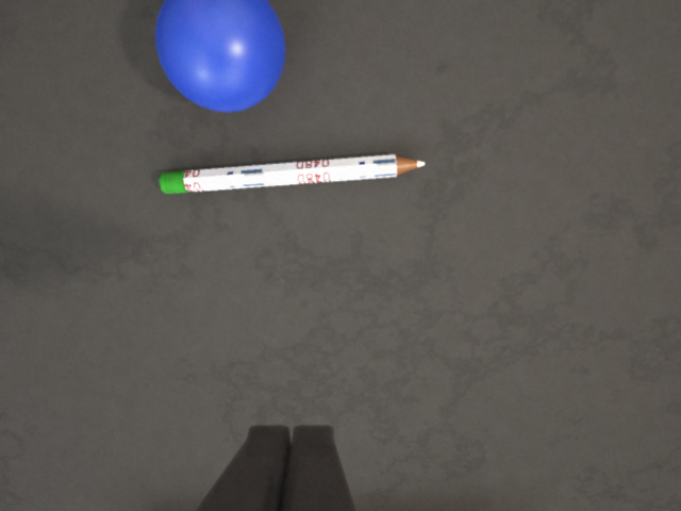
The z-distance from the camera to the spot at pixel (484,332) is 21 centimeters.
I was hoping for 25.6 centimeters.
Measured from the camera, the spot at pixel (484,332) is 21 centimeters away.
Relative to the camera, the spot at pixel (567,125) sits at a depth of 16.8 centimeters.
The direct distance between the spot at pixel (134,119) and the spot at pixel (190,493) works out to 21.8 centimeters.
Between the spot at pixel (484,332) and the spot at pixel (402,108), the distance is 11 centimeters.
